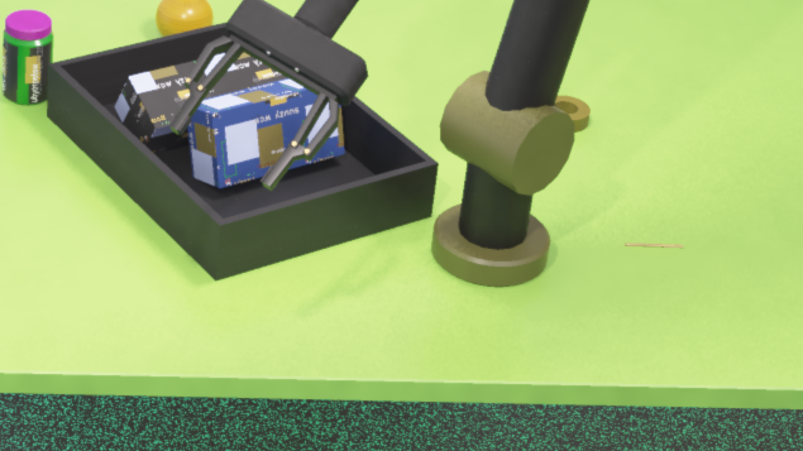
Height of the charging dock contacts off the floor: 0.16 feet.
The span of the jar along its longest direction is 0.4 feet.
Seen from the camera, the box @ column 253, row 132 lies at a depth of 9 feet.
